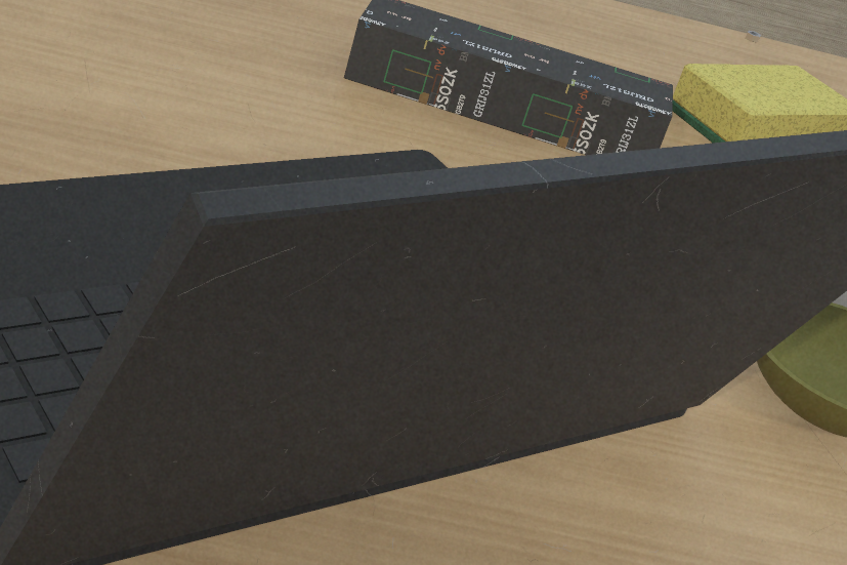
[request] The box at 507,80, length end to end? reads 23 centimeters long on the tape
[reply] 23 centimeters
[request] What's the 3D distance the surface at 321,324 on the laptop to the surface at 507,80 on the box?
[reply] roughly 56.6 centimeters
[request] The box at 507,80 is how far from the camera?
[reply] roughly 94 centimeters
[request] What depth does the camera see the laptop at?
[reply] roughly 40.1 centimeters
